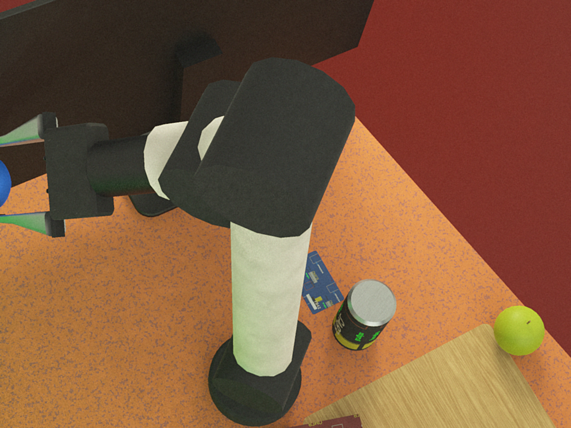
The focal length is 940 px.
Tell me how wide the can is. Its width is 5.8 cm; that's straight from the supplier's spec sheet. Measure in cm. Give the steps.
Real span = 5.8 cm, as given
There's nothing to calculate: the width is 5.8 cm.
